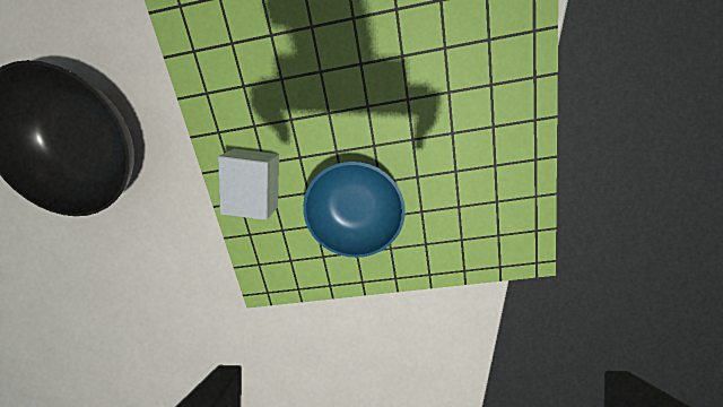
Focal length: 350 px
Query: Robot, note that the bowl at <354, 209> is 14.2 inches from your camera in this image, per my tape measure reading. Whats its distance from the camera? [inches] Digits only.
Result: 14.2
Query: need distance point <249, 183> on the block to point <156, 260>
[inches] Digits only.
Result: 6.9
